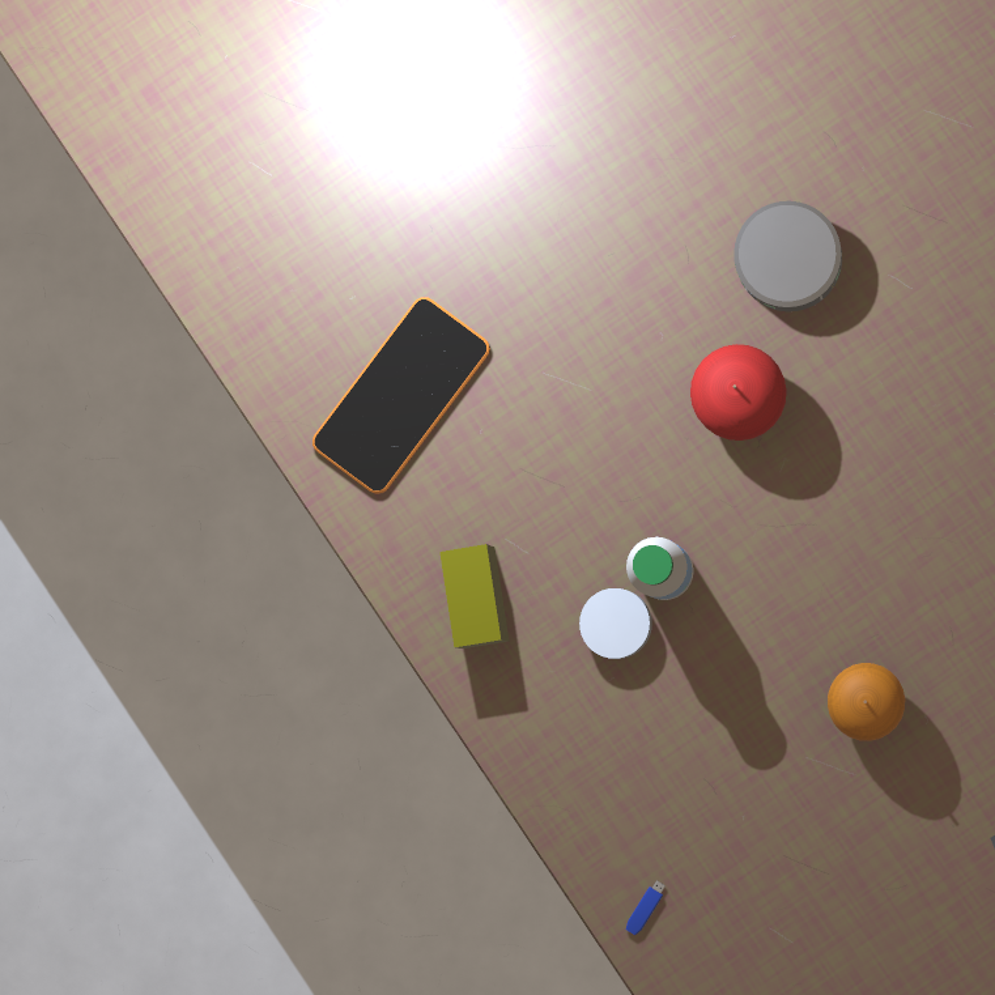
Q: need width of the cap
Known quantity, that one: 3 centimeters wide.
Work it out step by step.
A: Actual span ≈ 3.0 cm (as stated)
So the width is 3.0 cm.
